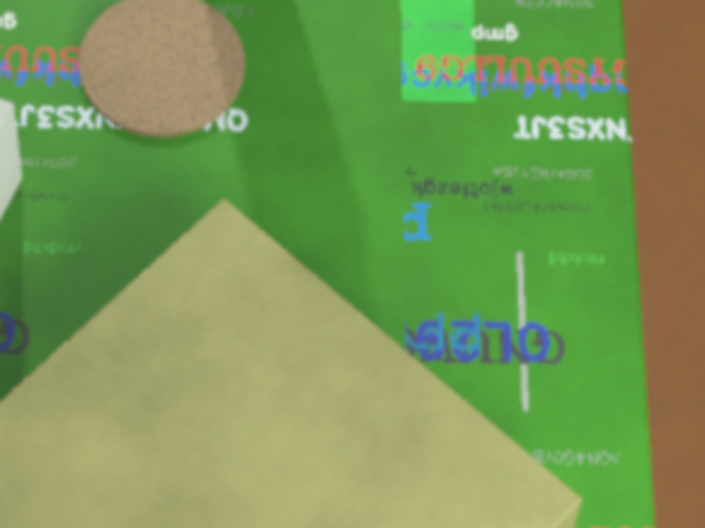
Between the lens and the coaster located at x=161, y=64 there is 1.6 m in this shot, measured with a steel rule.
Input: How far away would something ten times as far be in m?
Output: 16 m
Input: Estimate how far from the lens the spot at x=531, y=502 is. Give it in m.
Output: 1.44 m
